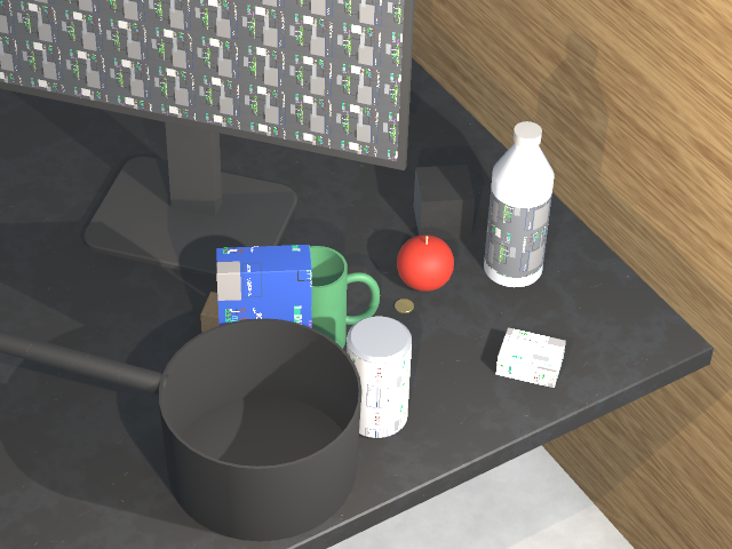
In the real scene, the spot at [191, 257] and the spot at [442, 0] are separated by 2.4 feet, point to point.
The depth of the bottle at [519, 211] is 6.4 feet.
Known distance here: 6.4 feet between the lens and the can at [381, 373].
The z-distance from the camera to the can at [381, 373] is 6.4 feet.
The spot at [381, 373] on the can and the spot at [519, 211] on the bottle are 1 foot apart.
